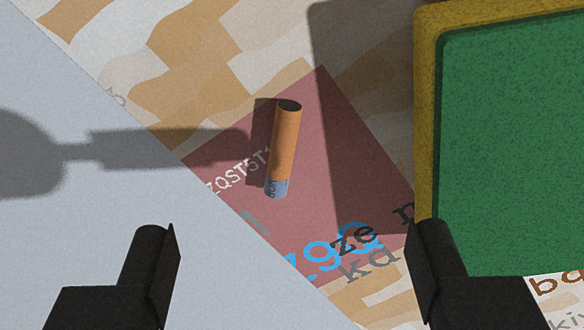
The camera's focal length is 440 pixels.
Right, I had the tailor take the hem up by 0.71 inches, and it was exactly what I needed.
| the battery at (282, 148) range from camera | 7 inches |
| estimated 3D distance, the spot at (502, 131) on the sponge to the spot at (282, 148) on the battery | 3.2 inches |
